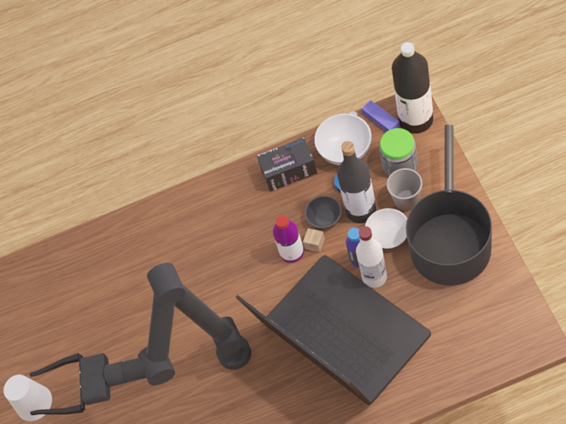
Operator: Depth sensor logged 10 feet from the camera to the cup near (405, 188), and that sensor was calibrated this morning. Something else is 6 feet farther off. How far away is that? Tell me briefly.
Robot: That would be 16 feet.
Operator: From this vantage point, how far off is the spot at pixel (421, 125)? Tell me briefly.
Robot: That's 10.2 feet.
